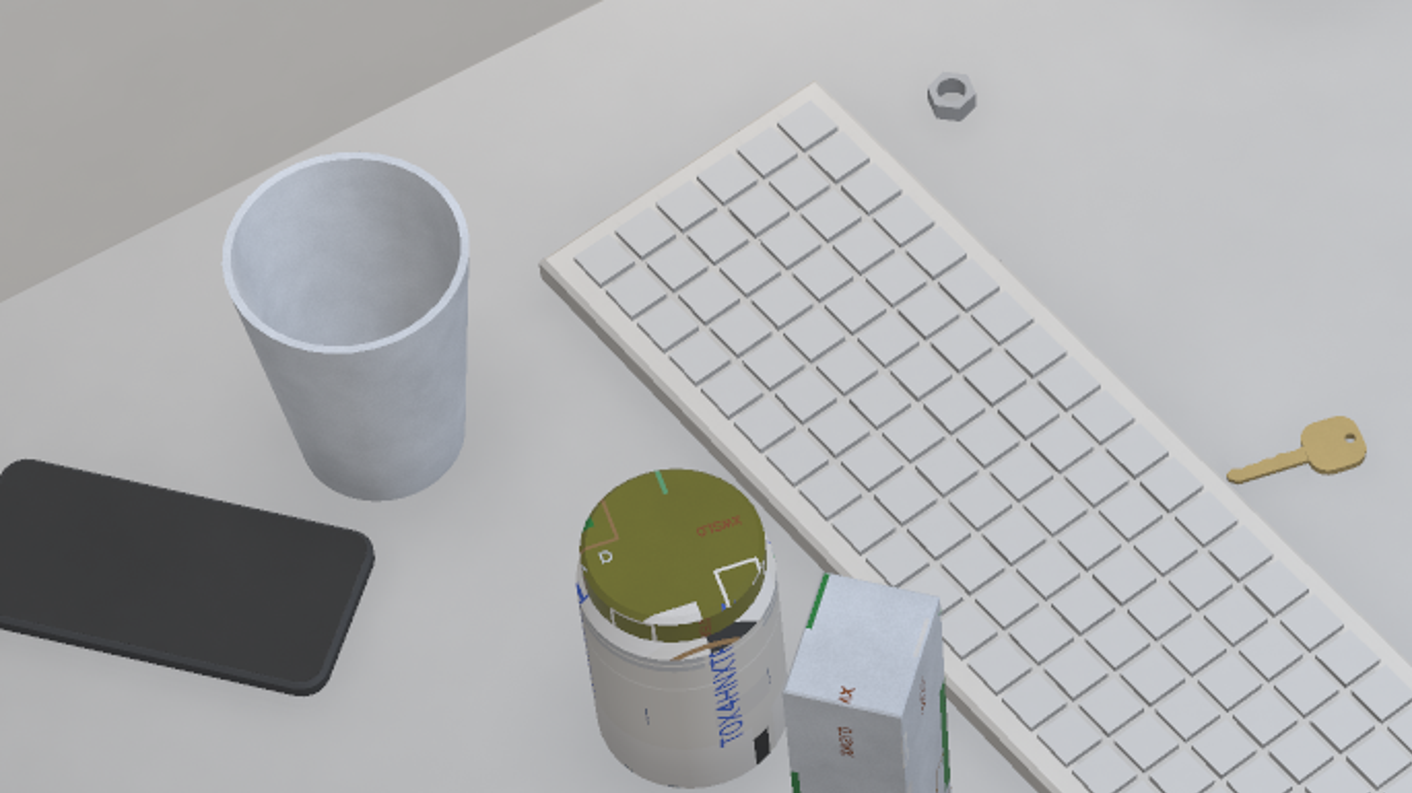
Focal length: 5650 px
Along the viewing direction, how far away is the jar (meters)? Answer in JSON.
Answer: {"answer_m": 1.88}
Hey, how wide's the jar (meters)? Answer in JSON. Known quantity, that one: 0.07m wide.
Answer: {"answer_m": 0.07}
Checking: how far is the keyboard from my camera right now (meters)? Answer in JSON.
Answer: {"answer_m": 2.14}
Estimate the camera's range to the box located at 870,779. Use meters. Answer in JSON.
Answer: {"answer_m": 1.94}
